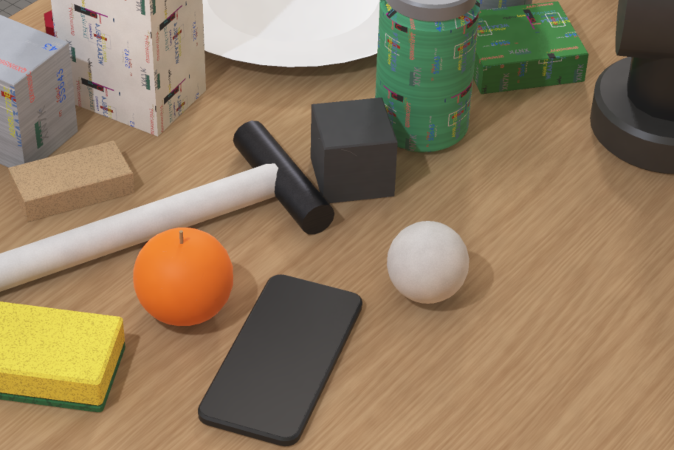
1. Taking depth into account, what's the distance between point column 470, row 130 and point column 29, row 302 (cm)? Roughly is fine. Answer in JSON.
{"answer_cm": 37}
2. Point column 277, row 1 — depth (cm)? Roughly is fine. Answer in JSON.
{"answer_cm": 142}
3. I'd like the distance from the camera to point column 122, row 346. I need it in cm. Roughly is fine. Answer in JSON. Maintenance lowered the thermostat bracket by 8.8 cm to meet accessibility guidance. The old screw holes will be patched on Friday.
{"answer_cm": 111}
